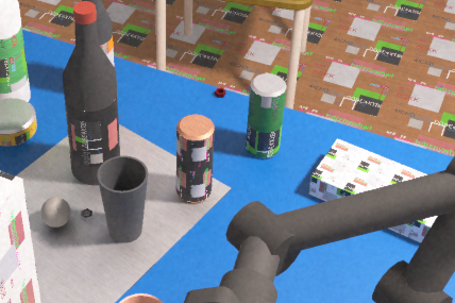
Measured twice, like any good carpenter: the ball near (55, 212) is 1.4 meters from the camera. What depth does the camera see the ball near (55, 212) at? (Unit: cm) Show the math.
Depth ~ 140.0 cm, as given
So the depth is 140.0 cm.
